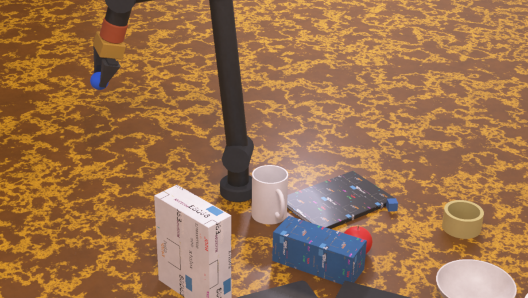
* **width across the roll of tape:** 0.09 m
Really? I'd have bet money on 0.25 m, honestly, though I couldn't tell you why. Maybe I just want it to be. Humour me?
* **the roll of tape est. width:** 0.09 m
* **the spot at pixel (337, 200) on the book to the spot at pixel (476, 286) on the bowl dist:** 0.42 m
